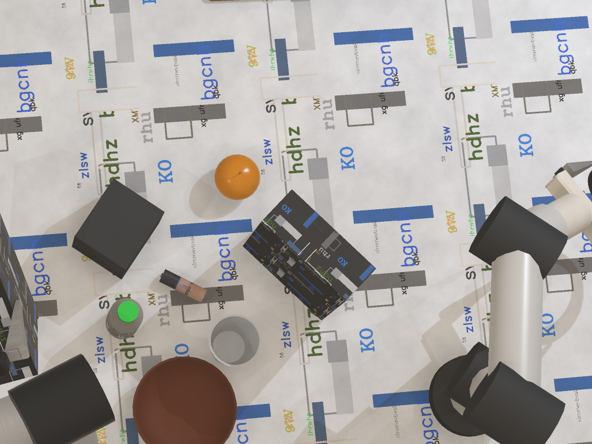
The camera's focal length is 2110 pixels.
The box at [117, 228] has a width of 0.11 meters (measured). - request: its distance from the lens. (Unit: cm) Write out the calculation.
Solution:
Physical size = 11.0 cm (given)
Endpoints: (91, 211), (143, 246)
Size in pixels = sqrt((143 - 91)^2 + (246 - 211)^2) = 63 px
Distance = focal length * physical size / size in pixels = 2110 * 11.0 / 63 = 368.4 cm
